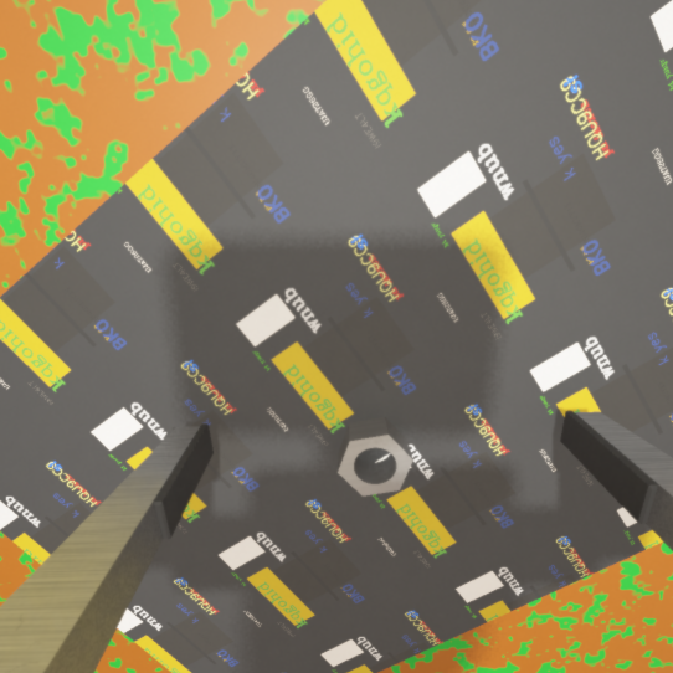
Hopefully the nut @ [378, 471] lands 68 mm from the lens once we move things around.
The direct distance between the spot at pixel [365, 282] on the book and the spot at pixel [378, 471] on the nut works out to 48 mm.
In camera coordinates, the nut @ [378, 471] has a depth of 96 mm.
